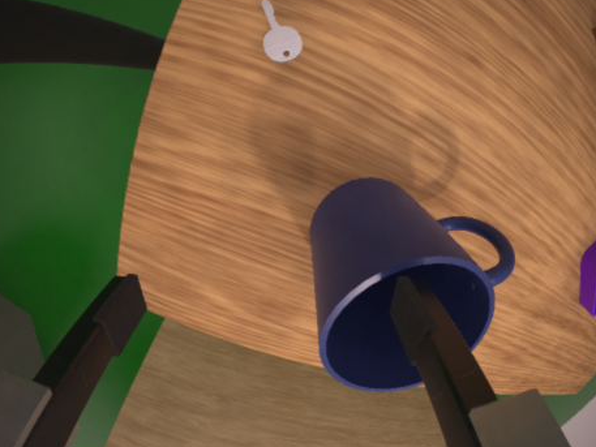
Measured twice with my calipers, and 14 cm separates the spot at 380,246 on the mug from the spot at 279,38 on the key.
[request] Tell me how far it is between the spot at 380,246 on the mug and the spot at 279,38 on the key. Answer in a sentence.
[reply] The stated value is 14 cm.
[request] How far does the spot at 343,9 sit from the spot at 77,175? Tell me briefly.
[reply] Straight line: 102.5 cm.
